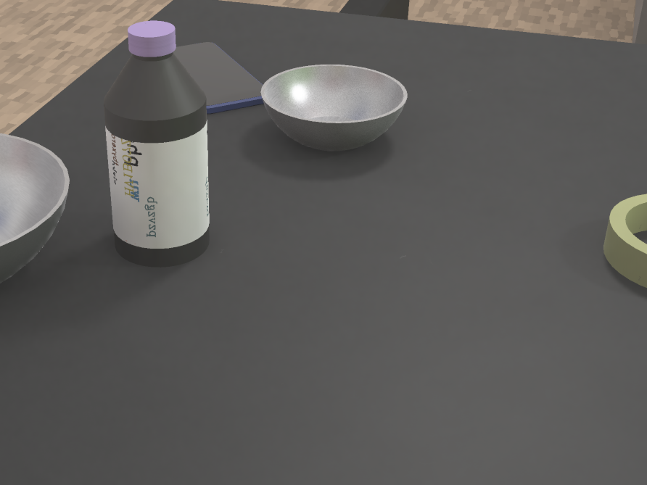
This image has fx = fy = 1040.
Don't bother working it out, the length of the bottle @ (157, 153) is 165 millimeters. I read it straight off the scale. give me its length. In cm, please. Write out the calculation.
Actual size ≈ 16.5 cm (given)
No estimate is needed, so the answer is 16.5 cm.
